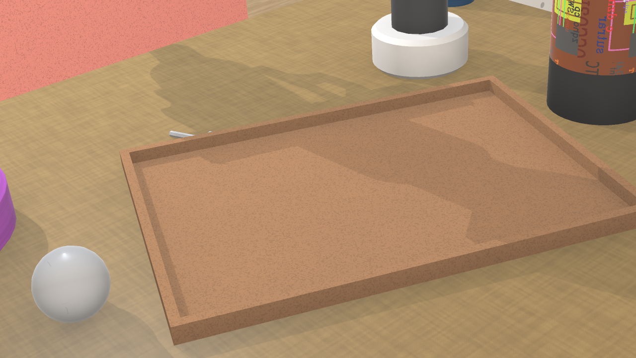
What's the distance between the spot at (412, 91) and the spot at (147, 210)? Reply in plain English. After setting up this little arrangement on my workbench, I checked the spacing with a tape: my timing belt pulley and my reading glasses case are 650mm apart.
~236mm
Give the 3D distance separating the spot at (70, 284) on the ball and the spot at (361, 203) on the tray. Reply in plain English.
Somewhere around 199mm.
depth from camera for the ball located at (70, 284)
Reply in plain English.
Roughly 495mm from the viewpoint.
